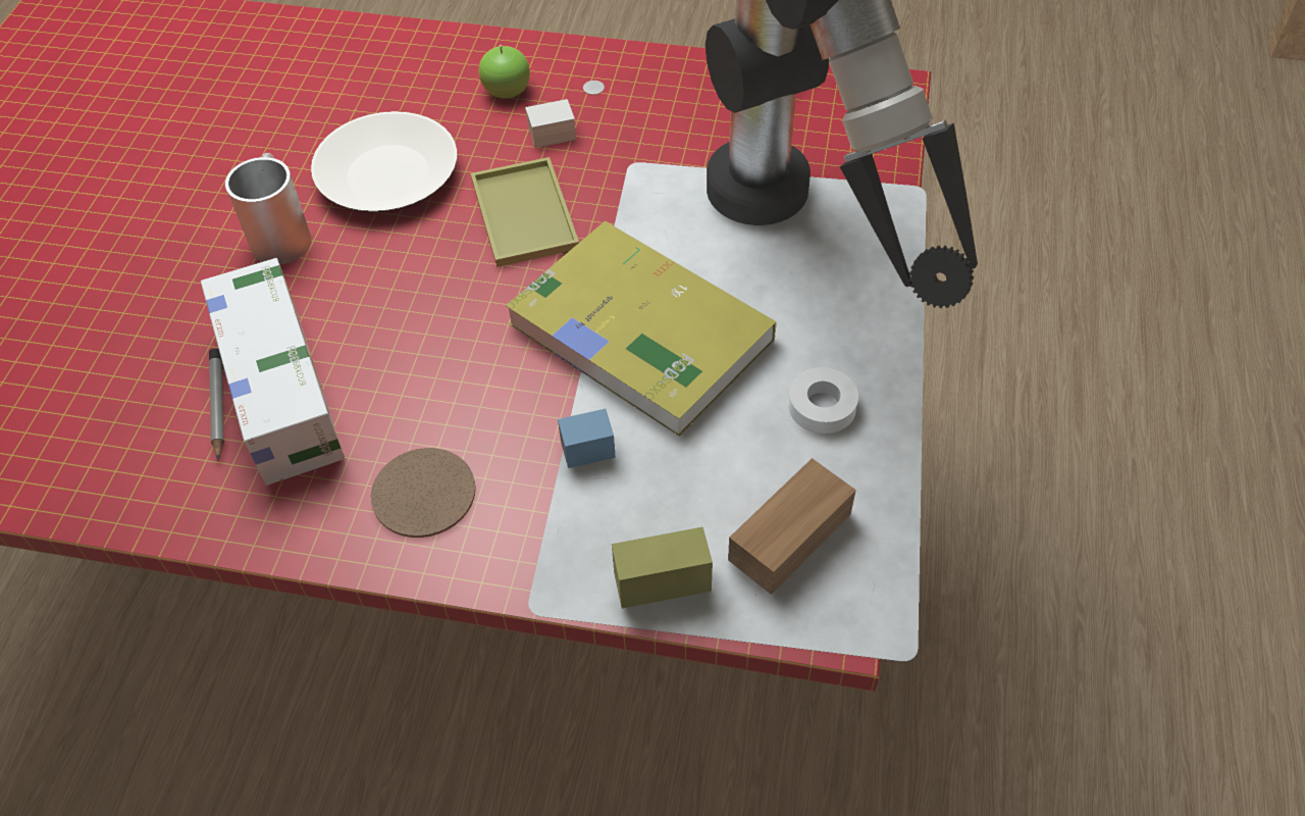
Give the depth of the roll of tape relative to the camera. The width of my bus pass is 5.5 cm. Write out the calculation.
Actual size ~ 6.6 cm
Edge pixels: (788, 400), (857, 400)
Size in the image = 857 - 788 = 69 px
Focal length ~ 1230 px
Distance from the camera = focal length * actual size / size in the image = 1230 * 6.6 / 69 = 117.7 cm
